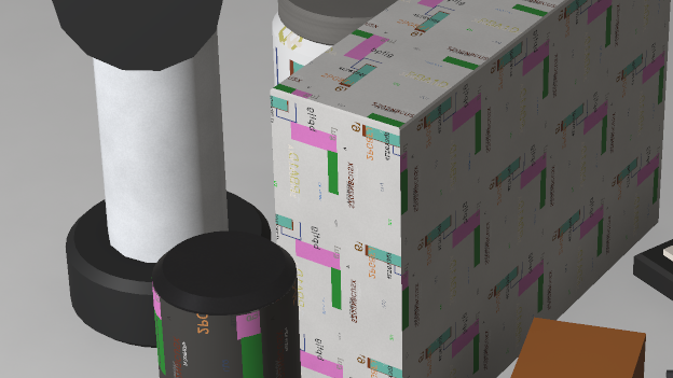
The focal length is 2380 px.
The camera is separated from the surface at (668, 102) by 1244 millimetres.
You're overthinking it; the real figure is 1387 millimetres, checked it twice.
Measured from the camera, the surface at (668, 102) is 1387 millimetres away.
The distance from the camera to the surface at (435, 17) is 1092 millimetres.
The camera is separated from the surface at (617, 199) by 1219 millimetres.
